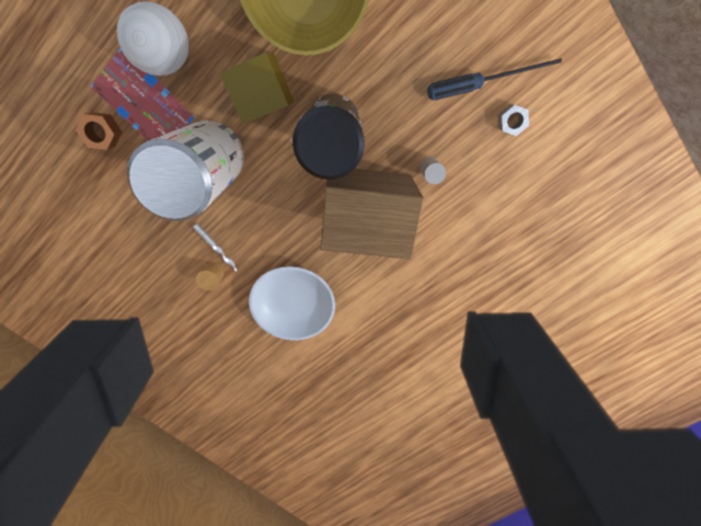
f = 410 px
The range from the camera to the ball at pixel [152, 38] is 33.7 cm.
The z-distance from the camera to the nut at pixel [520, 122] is 41.3 cm.
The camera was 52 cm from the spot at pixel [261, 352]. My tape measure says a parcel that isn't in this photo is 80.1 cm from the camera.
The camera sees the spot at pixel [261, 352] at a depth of 52 cm.
